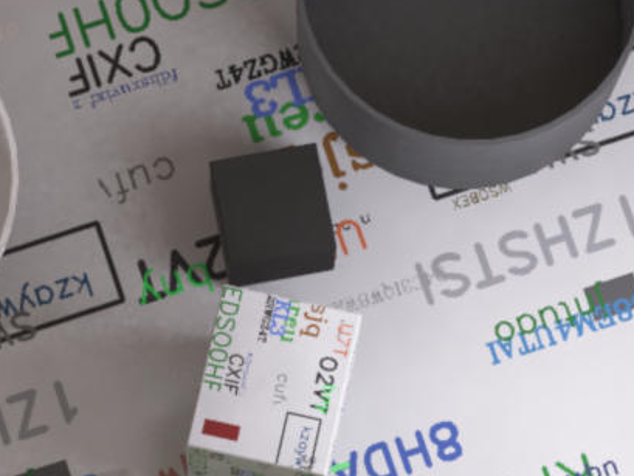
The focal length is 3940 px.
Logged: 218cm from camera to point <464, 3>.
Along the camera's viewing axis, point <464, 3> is 218cm out.
